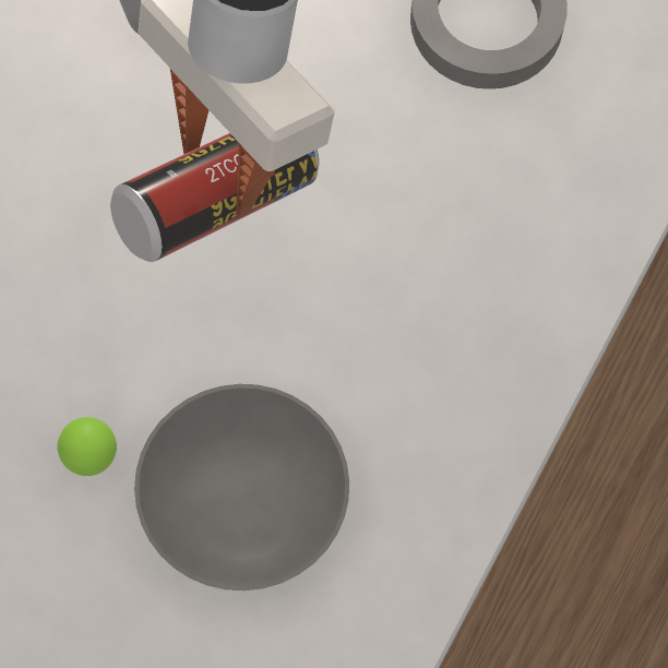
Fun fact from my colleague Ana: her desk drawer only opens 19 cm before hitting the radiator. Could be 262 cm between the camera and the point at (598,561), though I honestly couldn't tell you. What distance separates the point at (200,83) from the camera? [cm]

~122 cm

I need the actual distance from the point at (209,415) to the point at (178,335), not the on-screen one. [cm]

~7 cm

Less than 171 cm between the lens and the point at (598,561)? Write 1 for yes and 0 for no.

0

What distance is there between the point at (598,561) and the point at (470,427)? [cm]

~70 cm

